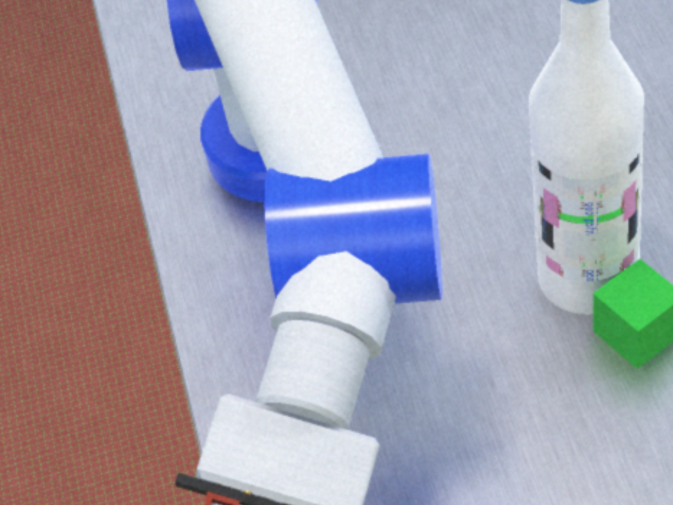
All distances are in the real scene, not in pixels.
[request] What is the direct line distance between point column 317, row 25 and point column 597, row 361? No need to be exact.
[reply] 34 centimetres
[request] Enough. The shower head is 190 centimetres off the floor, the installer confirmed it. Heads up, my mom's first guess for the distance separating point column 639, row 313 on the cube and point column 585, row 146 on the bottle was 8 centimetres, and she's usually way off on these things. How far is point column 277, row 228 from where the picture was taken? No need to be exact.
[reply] 97 centimetres
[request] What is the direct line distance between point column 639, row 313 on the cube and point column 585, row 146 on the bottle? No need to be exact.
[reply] 14 centimetres
